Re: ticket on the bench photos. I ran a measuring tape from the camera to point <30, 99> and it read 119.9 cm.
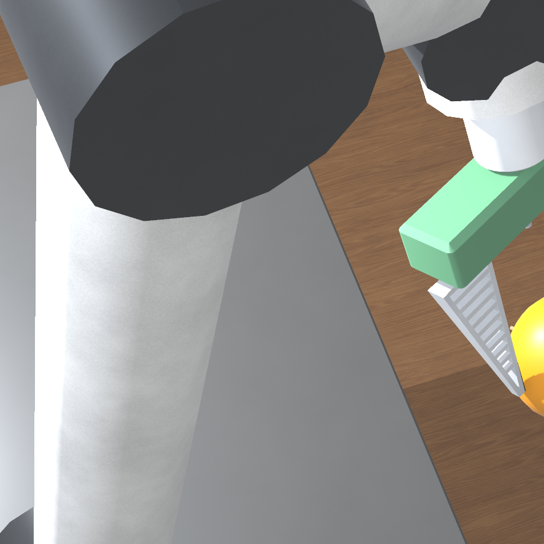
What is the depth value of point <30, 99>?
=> 119.9 cm
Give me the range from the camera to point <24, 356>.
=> 107.3 cm
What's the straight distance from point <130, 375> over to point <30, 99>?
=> 71.7 cm
